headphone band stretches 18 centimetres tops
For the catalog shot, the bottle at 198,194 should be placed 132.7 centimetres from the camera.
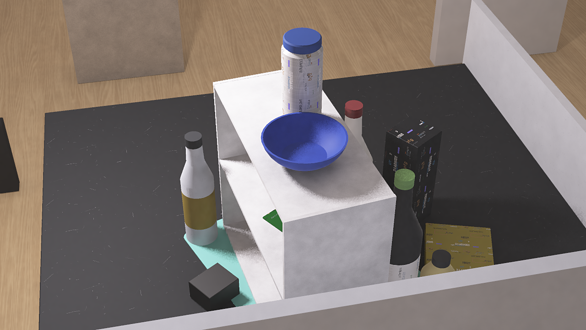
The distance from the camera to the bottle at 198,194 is 147.3 centimetres.
